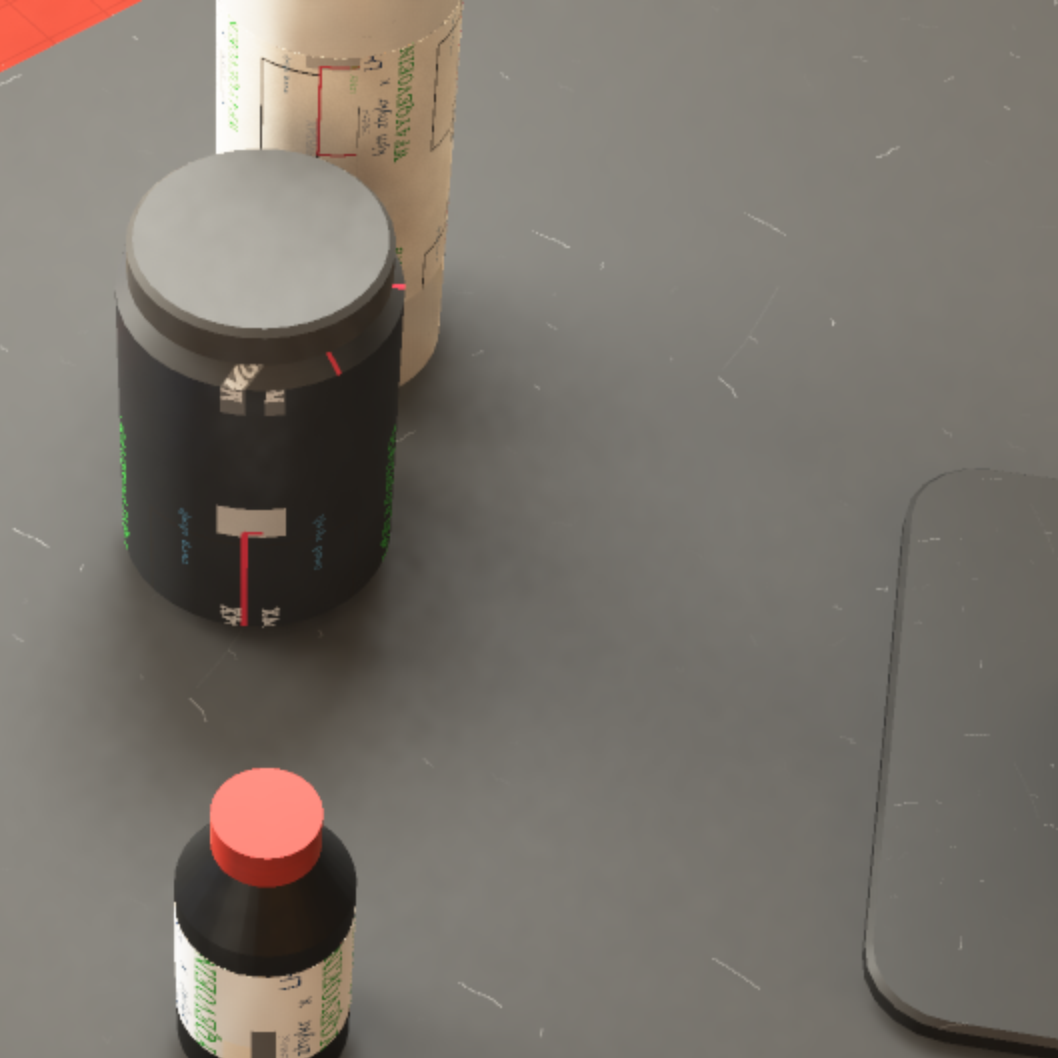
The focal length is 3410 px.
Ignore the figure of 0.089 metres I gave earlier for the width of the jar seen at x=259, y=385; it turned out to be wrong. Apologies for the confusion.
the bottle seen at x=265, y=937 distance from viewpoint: 0.913 metres
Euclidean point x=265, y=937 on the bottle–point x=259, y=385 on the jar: 0.171 metres
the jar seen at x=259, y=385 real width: 0.084 metres
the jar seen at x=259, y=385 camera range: 0.986 metres
